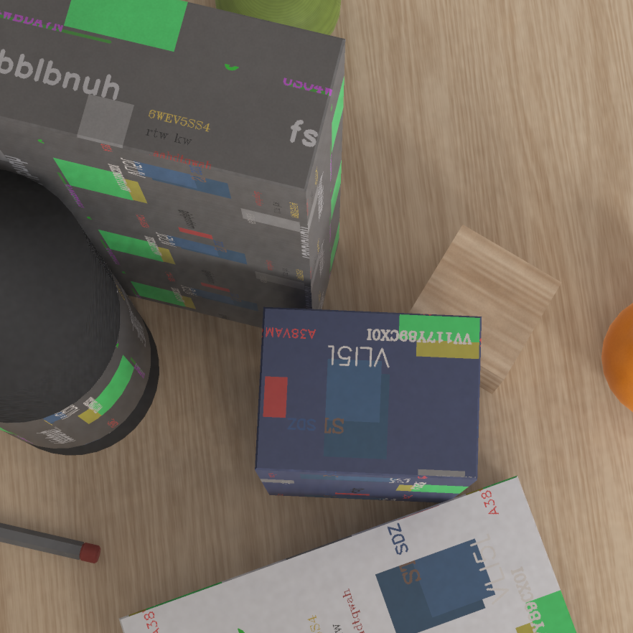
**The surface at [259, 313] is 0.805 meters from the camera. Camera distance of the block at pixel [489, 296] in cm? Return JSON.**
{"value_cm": 79.2}

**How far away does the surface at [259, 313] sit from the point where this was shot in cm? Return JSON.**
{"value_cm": 80.5}

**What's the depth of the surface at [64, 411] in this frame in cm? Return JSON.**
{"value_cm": 68.4}

